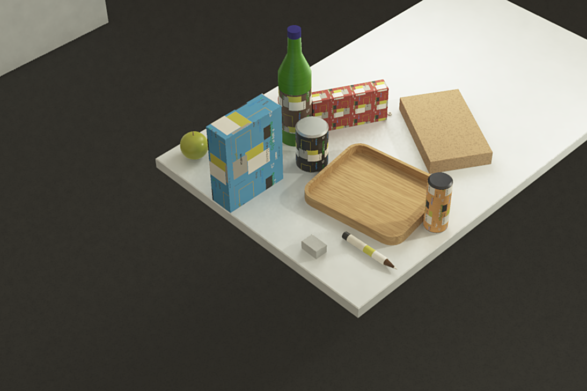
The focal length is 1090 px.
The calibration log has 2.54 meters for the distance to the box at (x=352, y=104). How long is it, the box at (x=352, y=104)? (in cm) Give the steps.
Distance = 254.0 cm (given)
Endpoints: (311, 113), (387, 98)
Apparent size = √((387 − 311)² + (113 − 98)²) = 77 px
Real size = distance × apparent size ÷ focal length = 254.0 × 77 ÷ 1090 = 17.9 cm
